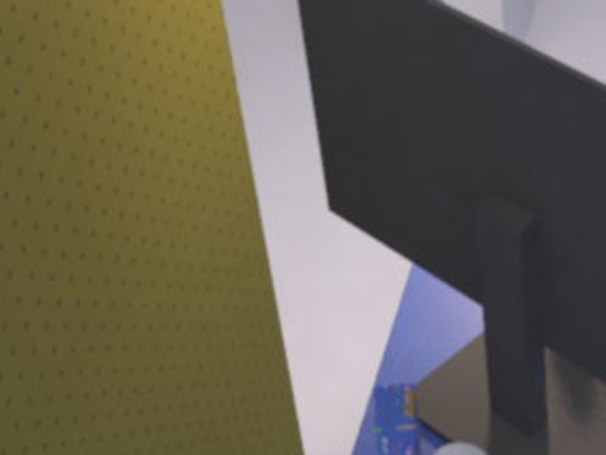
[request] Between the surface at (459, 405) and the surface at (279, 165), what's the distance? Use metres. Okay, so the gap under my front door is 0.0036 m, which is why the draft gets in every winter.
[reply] 1.51 m.
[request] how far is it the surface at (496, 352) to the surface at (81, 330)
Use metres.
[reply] 0.42 m.
